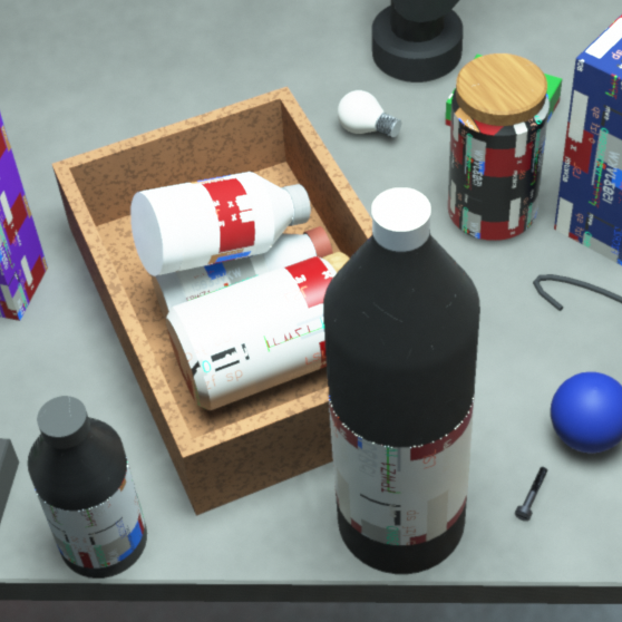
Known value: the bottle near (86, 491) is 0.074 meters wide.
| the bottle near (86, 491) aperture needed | 0.074 meters. |
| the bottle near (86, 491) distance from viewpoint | 1.084 meters. |
